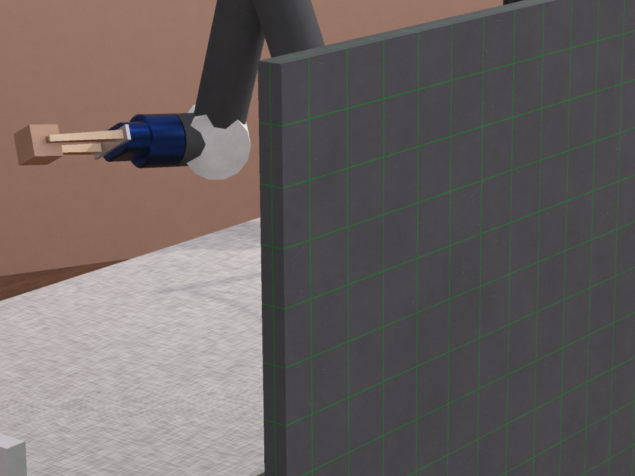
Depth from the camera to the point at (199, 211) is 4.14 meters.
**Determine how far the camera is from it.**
4.14 meters

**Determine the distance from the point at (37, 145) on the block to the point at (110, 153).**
about 0.1 meters

